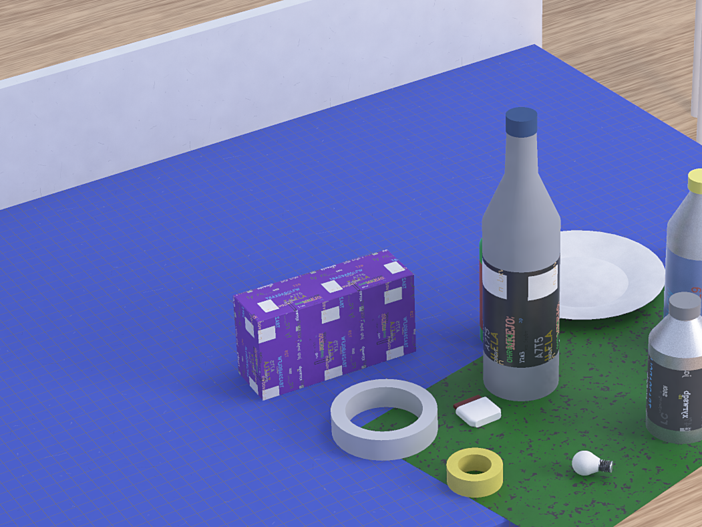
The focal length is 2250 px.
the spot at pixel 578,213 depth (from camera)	2.55 m
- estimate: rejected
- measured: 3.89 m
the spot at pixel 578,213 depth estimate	3.89 m
